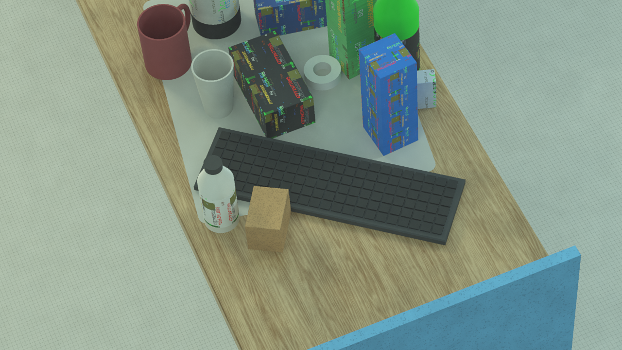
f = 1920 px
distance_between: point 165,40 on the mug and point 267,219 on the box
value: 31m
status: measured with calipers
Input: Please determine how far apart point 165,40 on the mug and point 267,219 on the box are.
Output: About 0.4m, going by the photo. Is 31m a typo?
